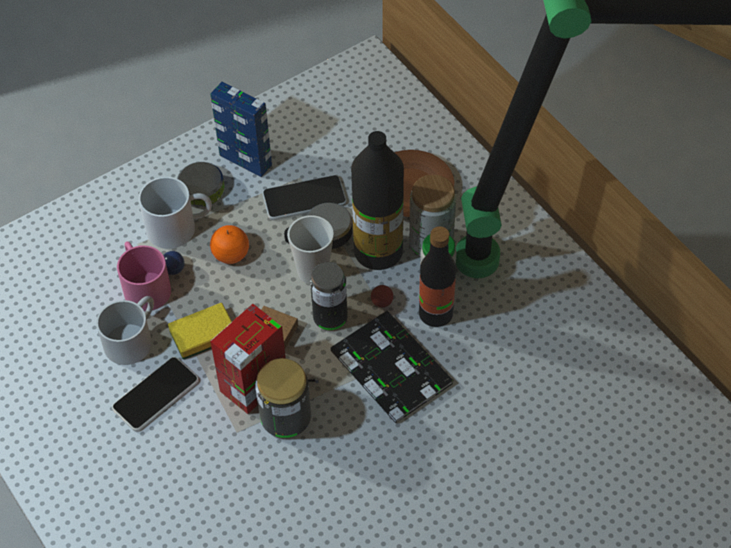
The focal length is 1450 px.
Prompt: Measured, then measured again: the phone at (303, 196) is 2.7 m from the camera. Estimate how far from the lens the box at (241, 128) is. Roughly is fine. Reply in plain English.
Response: It's 2.7 m away.

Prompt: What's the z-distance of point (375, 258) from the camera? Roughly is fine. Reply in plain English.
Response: The camera is 2.6 m from point (375, 258).

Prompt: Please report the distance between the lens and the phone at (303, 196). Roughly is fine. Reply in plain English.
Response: I'll go with the given 2.7 m.

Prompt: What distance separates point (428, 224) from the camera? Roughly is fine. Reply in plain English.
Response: 2.5 m from the camera.

